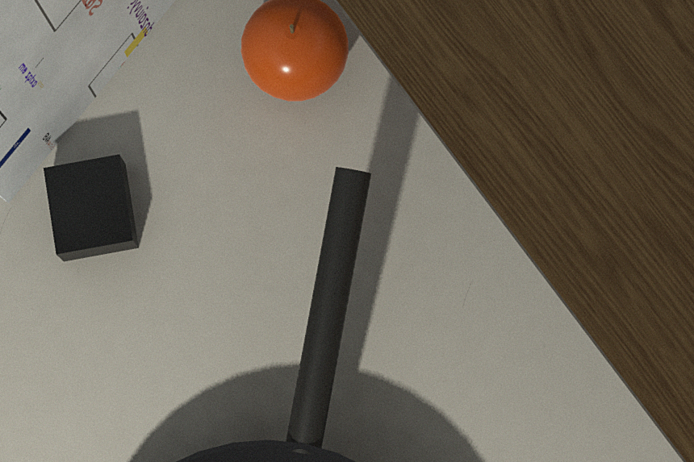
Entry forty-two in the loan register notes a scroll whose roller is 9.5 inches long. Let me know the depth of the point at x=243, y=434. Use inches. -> About 38 inches
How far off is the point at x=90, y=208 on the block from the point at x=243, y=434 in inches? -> About 6.7 inches
